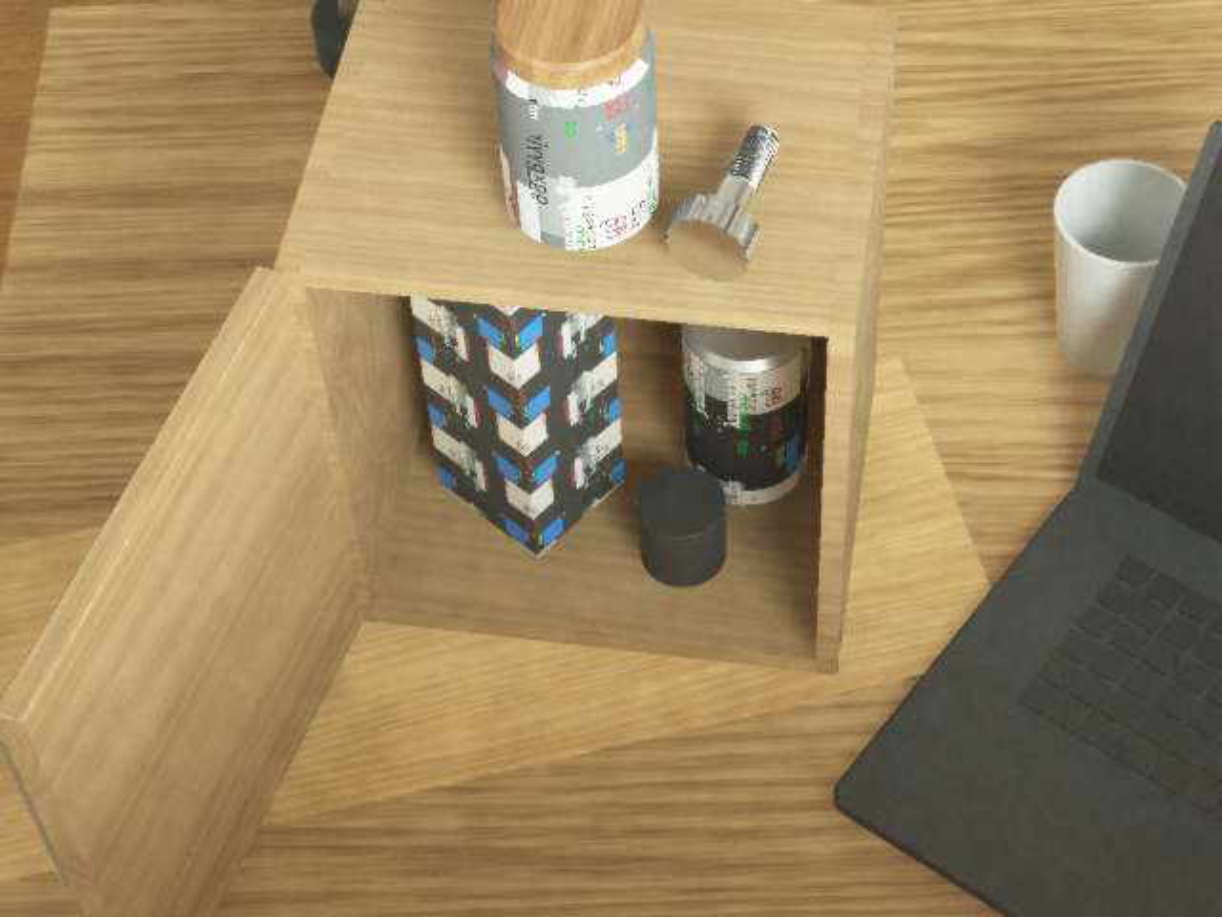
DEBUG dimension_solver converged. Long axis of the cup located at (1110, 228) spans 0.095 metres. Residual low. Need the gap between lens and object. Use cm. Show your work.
True size ≈ 9.5 cm (your figure)
Endpoints: (1062, 349), (1133, 162)
Size in pixels = sqrt((1133 - 1062)^2 + (349 - 162)^2) = 200 px
Focal length ≈ 2510 px
Depth = focal length * true size / size in pixels = 2510 * 9.5 / 200 = 119.2 cm
